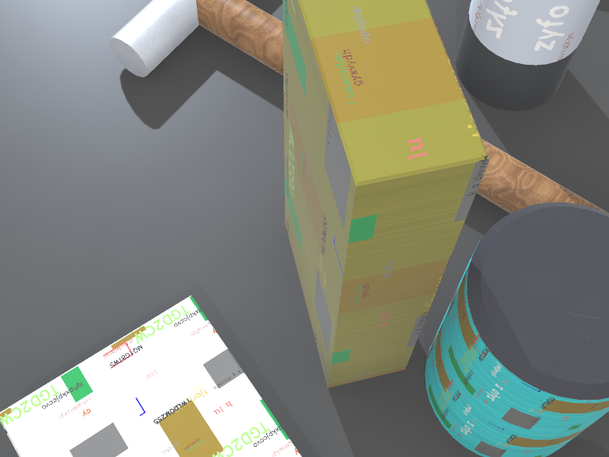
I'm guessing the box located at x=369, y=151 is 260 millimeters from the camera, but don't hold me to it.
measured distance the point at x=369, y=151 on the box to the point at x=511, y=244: 95 millimeters.
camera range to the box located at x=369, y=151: 220 millimeters.
